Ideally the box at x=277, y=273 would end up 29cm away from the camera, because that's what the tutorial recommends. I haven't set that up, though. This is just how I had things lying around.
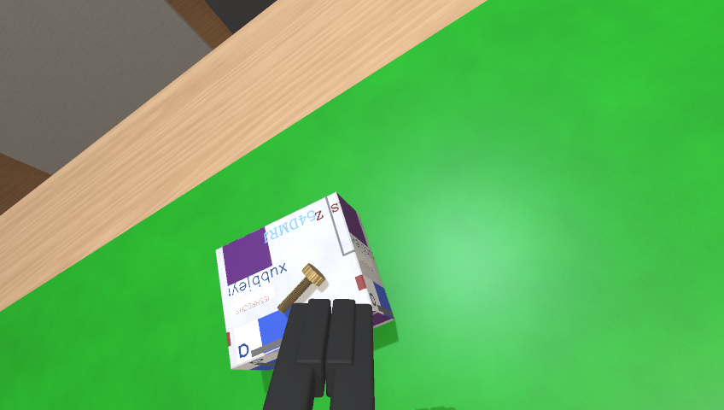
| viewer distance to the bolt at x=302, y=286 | 20cm |
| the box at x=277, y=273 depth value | 22cm |
